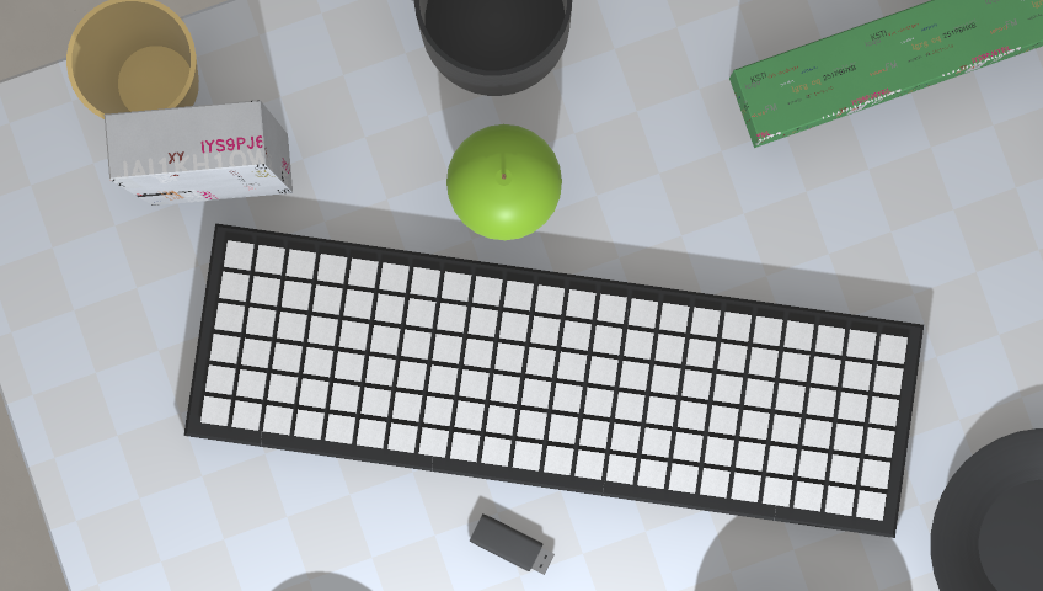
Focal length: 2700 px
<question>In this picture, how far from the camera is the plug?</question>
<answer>around 1.63m</answer>
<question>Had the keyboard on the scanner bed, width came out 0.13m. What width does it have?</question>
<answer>0.13m</answer>
